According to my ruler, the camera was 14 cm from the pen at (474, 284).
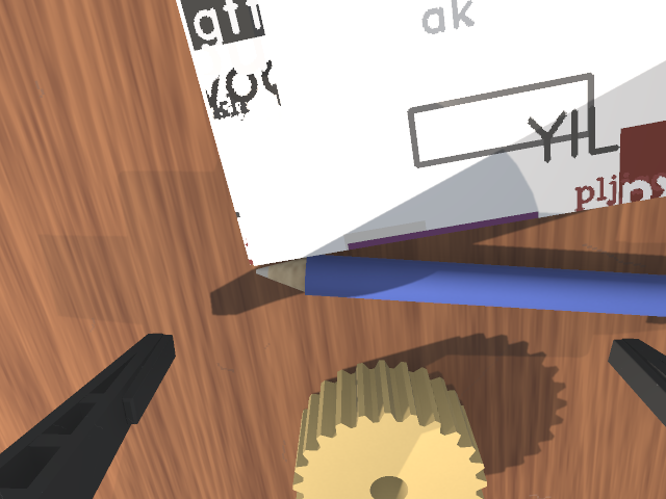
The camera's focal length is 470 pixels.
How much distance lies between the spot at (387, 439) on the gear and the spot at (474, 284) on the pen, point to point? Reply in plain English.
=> I get 5.4 cm.
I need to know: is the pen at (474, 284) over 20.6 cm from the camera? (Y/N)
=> N
